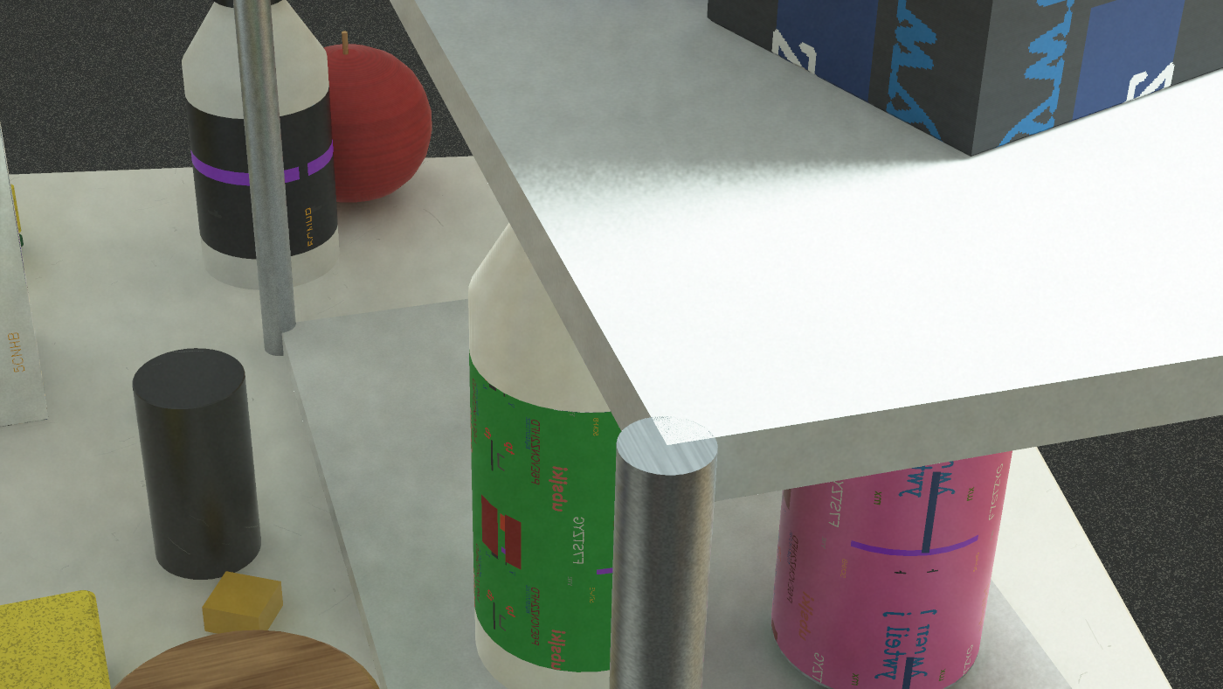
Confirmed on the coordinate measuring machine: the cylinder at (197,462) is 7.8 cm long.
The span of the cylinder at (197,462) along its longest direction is 7.8 cm.
